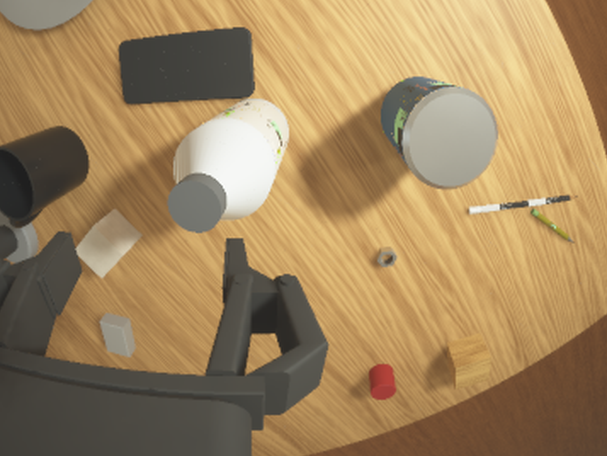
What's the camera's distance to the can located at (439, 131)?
241 millimetres
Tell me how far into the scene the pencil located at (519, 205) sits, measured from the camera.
371 millimetres
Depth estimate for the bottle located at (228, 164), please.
212 millimetres
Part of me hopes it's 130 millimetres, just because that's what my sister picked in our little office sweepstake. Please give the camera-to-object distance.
212 millimetres
